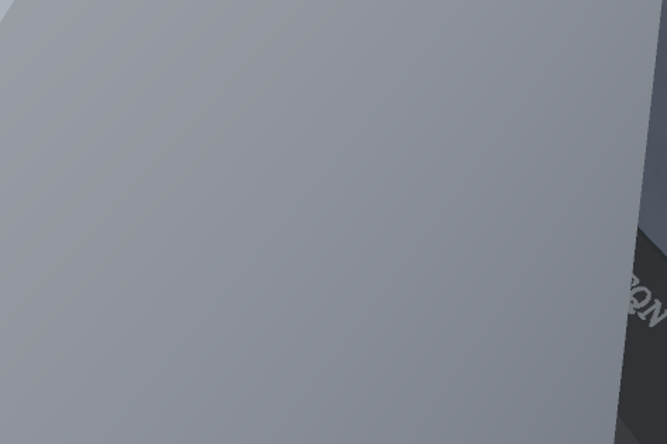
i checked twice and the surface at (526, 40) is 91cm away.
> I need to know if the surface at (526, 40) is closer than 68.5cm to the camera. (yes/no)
No.
